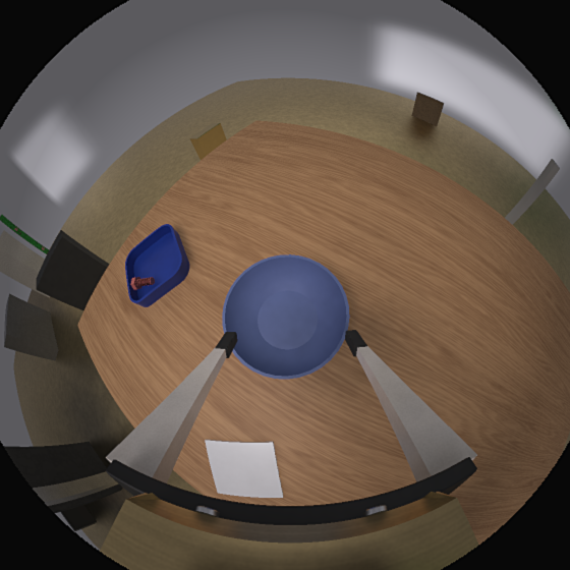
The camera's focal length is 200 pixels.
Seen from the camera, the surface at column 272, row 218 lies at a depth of 28cm.
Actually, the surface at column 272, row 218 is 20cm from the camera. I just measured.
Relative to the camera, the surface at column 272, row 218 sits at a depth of 20cm.
